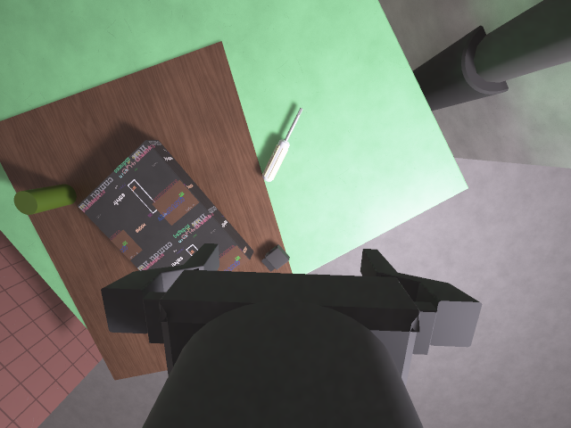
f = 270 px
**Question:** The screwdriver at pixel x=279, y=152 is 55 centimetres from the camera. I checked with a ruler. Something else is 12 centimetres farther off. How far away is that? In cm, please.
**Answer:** 67

